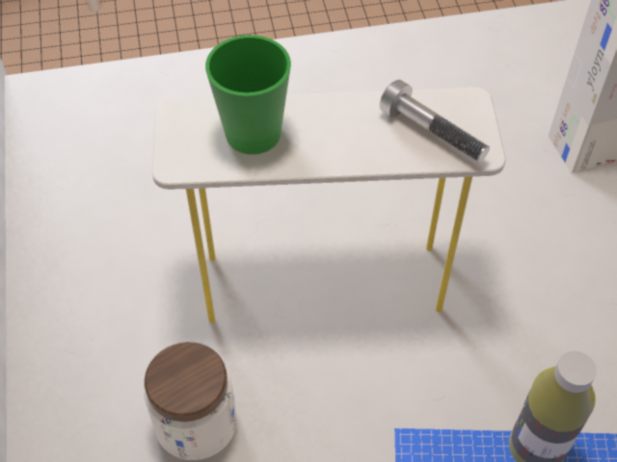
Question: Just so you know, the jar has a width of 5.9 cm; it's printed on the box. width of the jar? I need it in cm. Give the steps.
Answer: True size = 5.9 cm (as stated)
Answer: 5.9 cm
